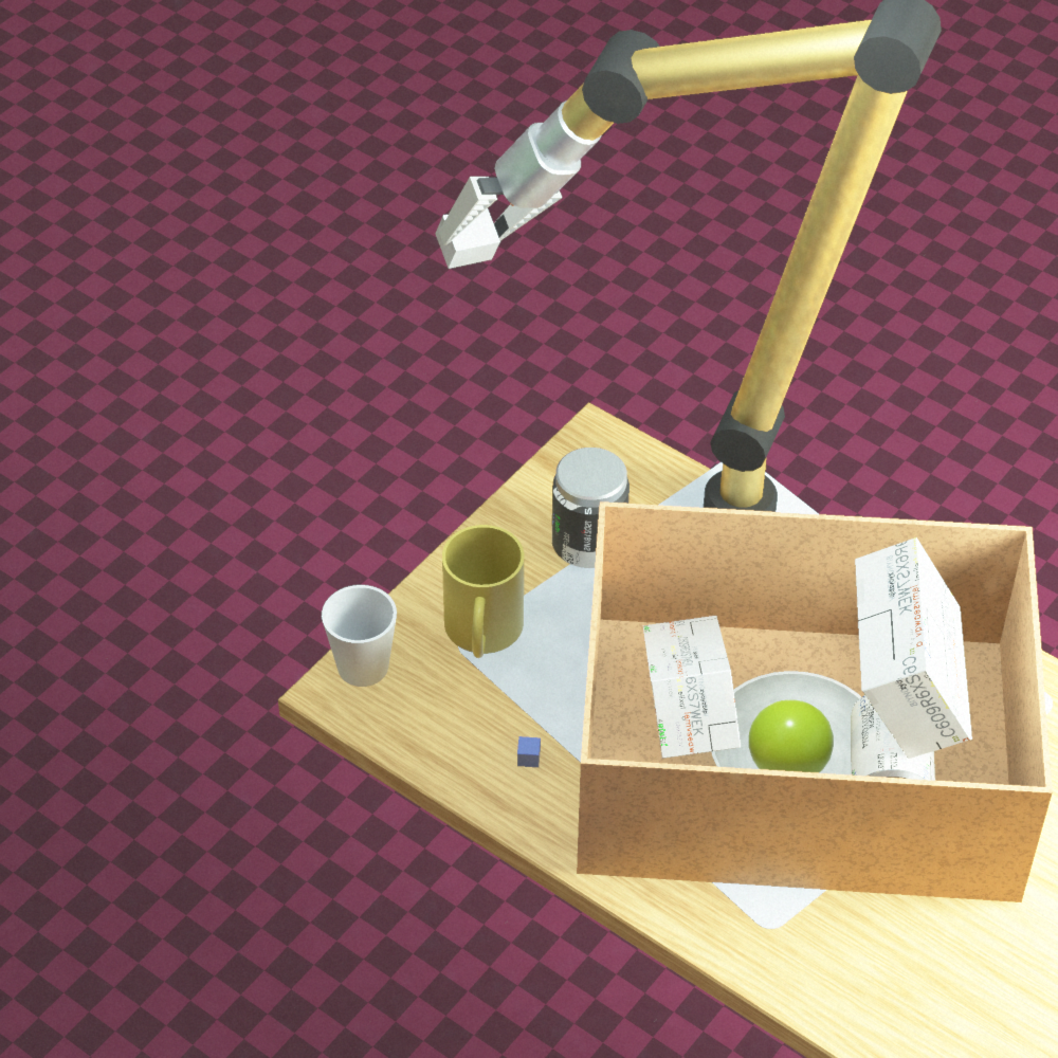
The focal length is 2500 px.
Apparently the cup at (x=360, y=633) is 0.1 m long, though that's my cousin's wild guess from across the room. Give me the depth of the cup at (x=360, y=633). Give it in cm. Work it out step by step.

True size ≈ 9.7 cm
Opposite edges: (359, 585), (359, 686)
Apparent size = 686 - 585 = 101 px
Distance = focal length × true size / apparent size = 2500 × 9.7 / 101 = 240.1 cm
